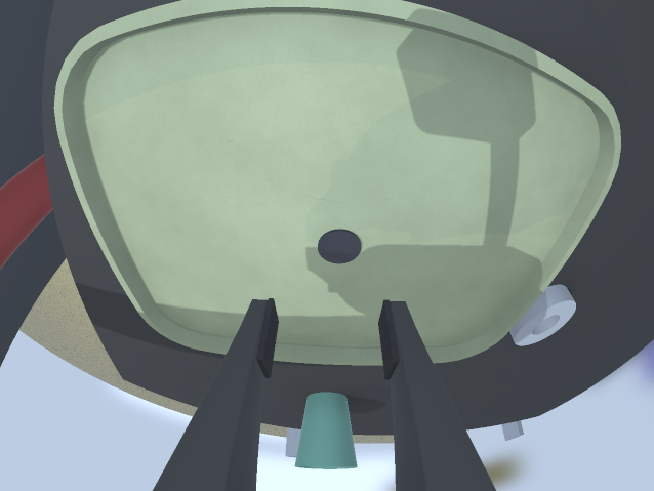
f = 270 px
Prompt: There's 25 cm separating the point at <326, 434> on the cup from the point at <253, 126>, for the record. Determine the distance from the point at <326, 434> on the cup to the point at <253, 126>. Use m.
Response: Using the given value, 0.25 metres.

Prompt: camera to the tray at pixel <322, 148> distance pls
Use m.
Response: That's 0.09 metres.

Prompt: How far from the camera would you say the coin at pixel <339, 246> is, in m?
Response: 0.116 metres.

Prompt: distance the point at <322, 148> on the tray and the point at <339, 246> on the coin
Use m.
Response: 0.044 metres

